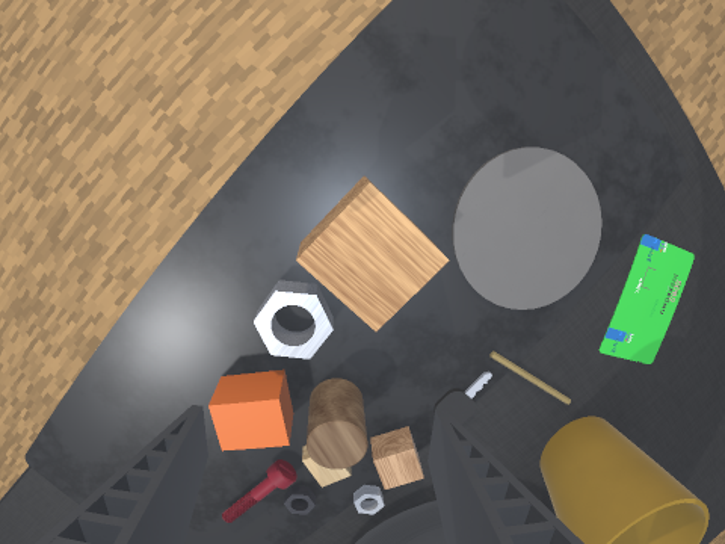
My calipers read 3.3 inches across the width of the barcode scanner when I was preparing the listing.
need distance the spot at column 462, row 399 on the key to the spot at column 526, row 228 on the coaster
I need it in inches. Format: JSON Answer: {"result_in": 4.5}
